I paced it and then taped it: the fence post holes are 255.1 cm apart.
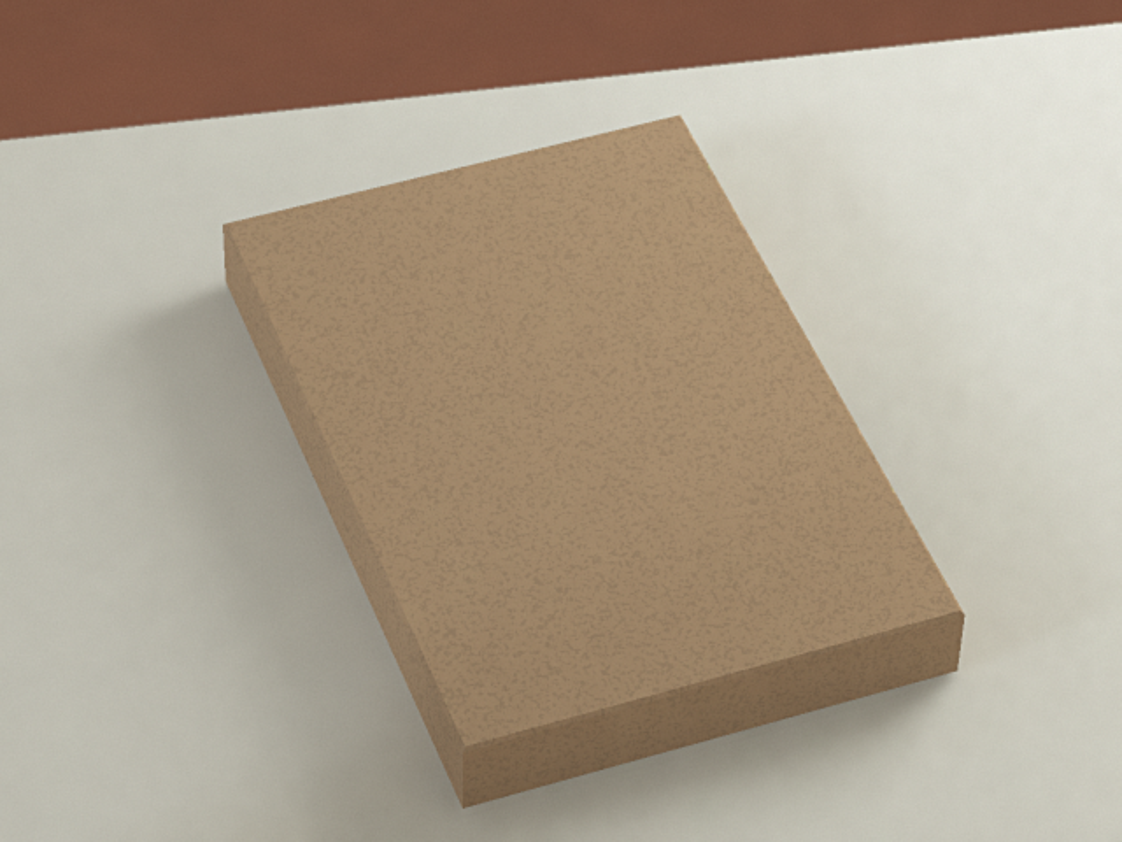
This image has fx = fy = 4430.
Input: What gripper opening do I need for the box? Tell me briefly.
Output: In reality, the box is 11.5 cm wide.
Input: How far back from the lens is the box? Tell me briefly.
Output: The camera sees the box at a depth of 96.7 cm.
